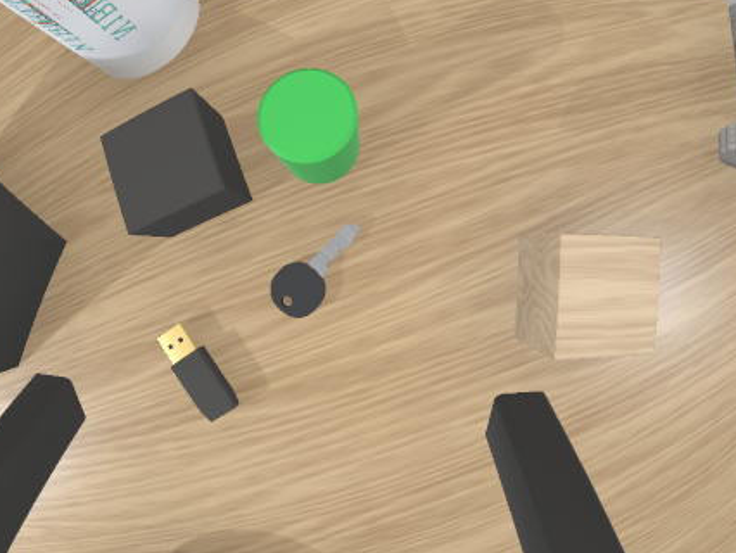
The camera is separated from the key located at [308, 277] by 16 cm.
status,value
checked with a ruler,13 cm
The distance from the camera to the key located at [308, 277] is 13 cm.
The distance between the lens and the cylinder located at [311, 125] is 9.6 cm.
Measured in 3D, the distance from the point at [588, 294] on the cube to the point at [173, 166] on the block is 10.8 cm.
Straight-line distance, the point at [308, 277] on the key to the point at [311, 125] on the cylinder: 4.8 cm.
